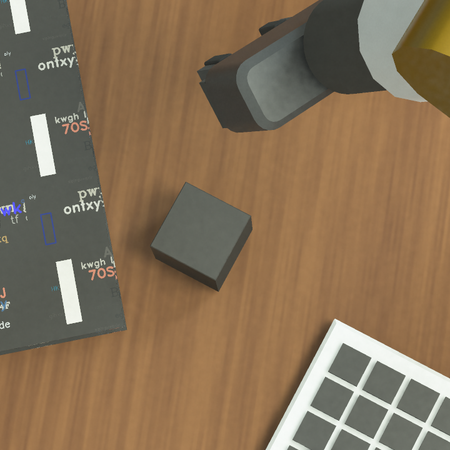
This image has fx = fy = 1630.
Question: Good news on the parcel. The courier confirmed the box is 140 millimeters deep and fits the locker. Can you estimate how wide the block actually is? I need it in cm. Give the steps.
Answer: Depth ≈ 80.4 cm
Endpoints: (166, 216), (237, 255)
Size in the image = √((237 - 166)² + (255 - 216)²) = 81 px
Physical size = depth × size in the image / focal length = 80.4 × 81 / 1630 = 4.0 cm
